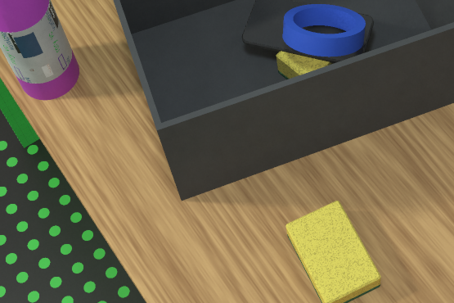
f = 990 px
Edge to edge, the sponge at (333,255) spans 6.9 cm.
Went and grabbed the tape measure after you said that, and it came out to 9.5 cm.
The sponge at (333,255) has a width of 9.5 cm.
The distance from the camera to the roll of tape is 157.5 cm.
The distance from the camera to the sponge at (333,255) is 150.3 cm.
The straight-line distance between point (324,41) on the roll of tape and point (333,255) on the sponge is 33.4 cm.
